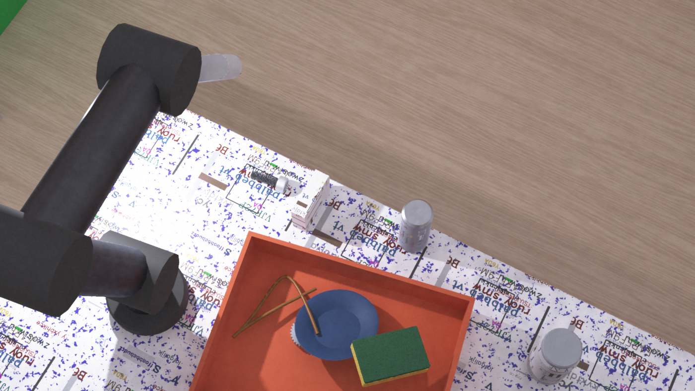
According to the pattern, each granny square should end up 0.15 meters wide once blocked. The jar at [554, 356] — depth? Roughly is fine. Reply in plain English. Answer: The distance from the camera to the jar at [554, 356] is 1.5 meters.
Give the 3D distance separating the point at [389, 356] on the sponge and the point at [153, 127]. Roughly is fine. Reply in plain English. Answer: From the point at [389, 356] on the sponge to the point at [153, 127] it is 0.6 meters.
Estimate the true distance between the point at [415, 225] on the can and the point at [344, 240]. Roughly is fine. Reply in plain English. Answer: As the crow flies, the point at [415, 225] on the can to the point at [344, 240] is 0.2 meters.
